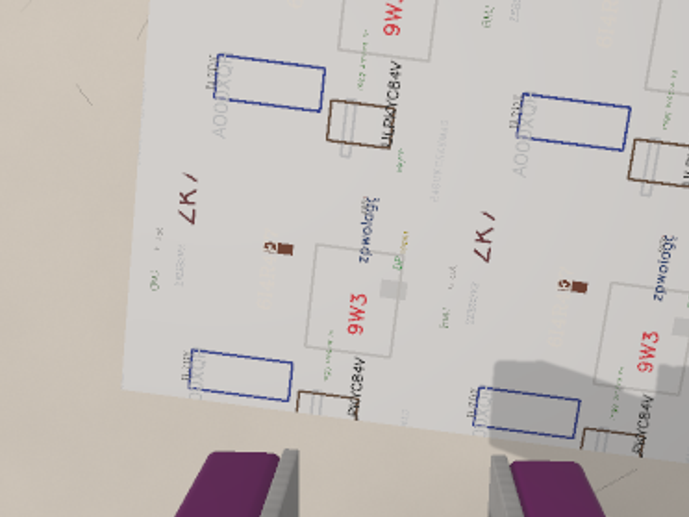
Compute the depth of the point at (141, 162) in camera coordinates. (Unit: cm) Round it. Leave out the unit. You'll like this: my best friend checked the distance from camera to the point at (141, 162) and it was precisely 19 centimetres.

19

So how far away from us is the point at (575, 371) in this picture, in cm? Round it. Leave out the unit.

19

